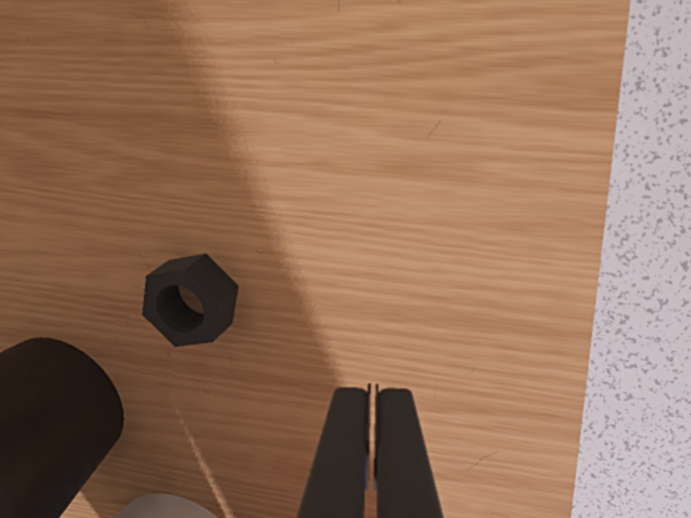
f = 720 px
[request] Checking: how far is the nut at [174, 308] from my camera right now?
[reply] The nut at [174, 308] is at a depth of 24.1 centimetres.
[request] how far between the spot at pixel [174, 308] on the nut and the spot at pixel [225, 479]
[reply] The vector from the spot at pixel [174, 308] on the nut to the spot at pixel [225, 479] has a length of 7.5 centimetres.
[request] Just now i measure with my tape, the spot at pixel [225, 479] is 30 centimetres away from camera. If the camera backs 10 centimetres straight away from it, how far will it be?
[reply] That comes to 40 centimetres.
